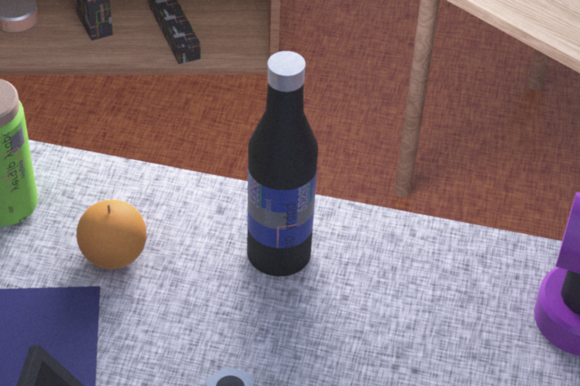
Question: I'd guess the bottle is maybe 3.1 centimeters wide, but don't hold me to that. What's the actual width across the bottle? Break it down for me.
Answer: Depth ≈ 105.5 cm
Edges: (248, 163), (317, 164)
Size in the image = √((317 - 248)² + (164 - 163)²) = 69 px
Focal length ≈ 1240 px
True size = depth · size in the image / focal length = 105.5 · 69 / 1240 = 5.9 cm
